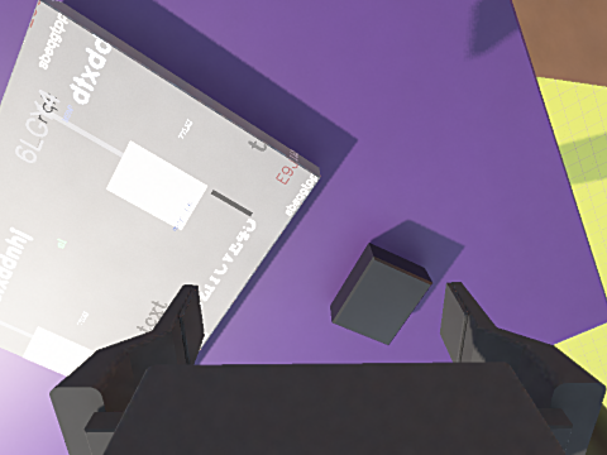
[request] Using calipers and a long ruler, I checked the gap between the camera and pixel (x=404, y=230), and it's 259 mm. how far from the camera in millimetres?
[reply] 259 mm
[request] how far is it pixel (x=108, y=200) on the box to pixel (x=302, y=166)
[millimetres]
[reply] 107 mm
